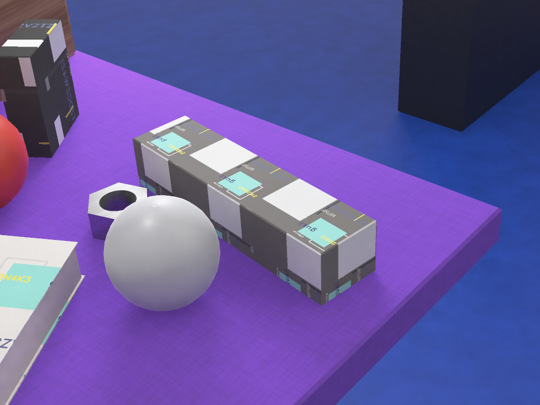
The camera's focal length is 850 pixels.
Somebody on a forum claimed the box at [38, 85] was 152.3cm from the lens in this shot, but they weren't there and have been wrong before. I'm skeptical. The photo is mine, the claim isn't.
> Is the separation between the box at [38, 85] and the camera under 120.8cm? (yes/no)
yes
